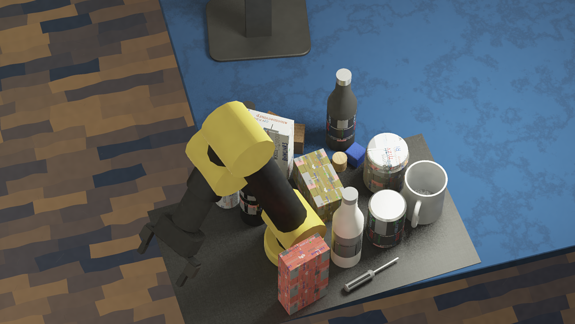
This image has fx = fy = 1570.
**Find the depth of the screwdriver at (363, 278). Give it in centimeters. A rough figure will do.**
307 cm

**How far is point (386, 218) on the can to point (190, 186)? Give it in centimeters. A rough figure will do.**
45 cm

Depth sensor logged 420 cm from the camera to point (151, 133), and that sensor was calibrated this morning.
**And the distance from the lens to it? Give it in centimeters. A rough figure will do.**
420 cm

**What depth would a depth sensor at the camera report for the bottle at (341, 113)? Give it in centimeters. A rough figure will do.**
317 cm

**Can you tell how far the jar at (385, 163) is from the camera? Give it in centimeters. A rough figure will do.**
314 cm

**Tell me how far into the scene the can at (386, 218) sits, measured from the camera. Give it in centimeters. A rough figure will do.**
307 cm

